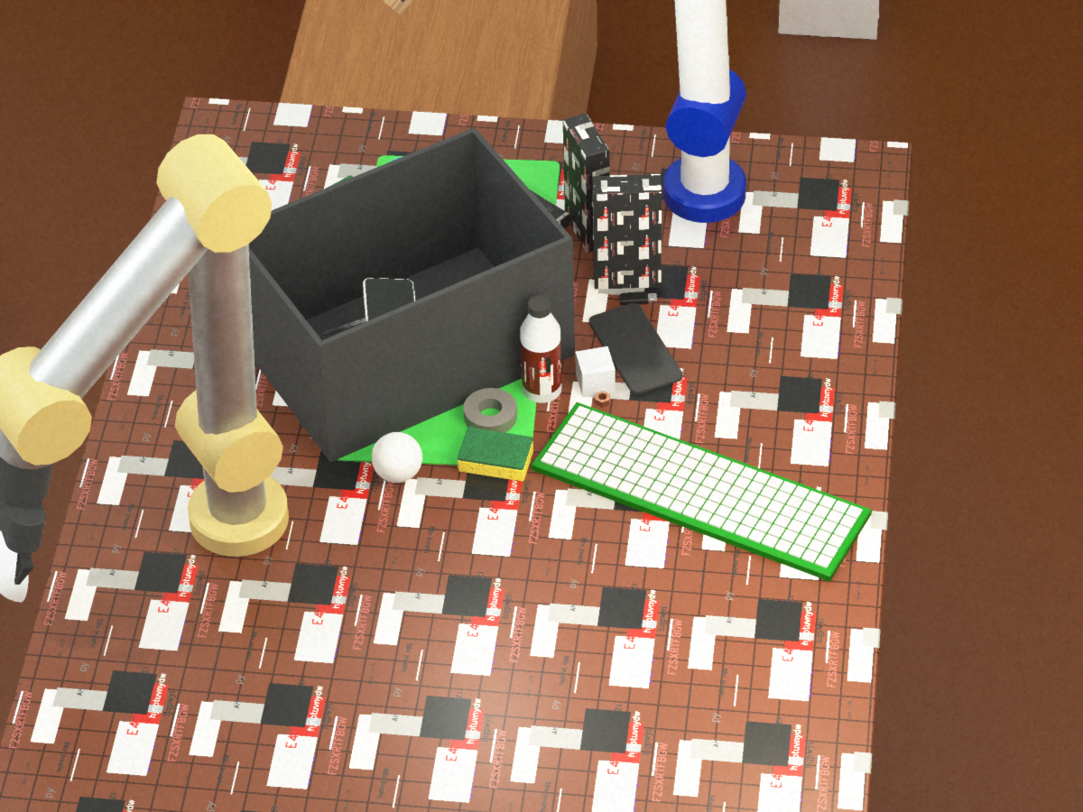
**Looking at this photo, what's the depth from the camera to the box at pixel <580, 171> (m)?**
About 4.8 m

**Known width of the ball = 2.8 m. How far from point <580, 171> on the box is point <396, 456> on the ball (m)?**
About 0.53 m

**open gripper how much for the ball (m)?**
It looks closer to 0.07 m, so I'd double-check that 2.8 m.

